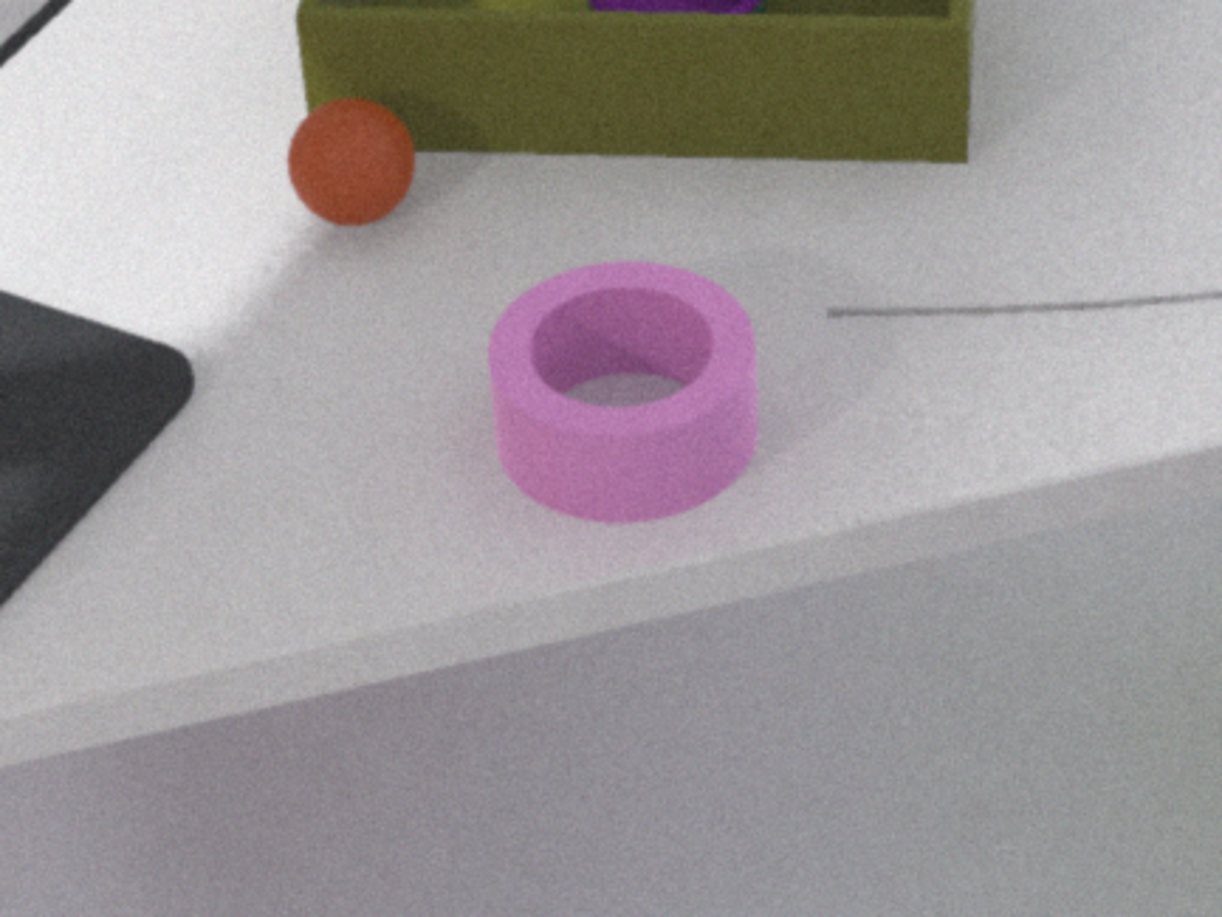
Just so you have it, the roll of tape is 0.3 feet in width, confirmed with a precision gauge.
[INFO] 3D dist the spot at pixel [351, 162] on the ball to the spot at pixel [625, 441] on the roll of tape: 0.6 feet.
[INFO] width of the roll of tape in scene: 0.3 feet.
